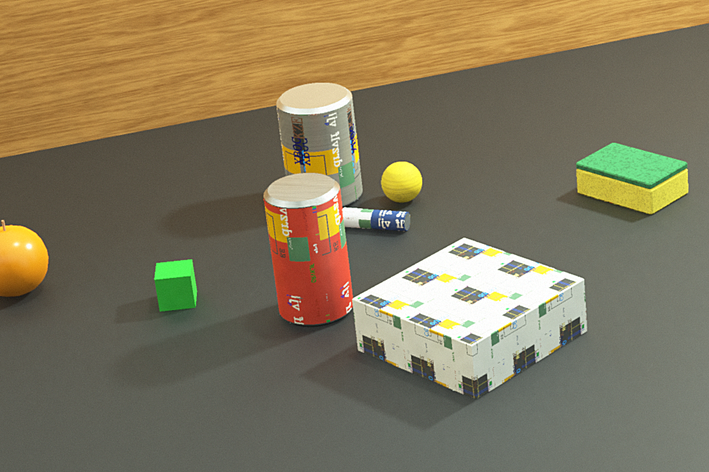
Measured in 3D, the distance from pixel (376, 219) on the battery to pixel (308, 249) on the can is 0.2 m.
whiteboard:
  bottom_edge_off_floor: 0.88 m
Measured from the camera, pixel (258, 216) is 1.95 m away.
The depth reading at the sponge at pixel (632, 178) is 1.86 m.
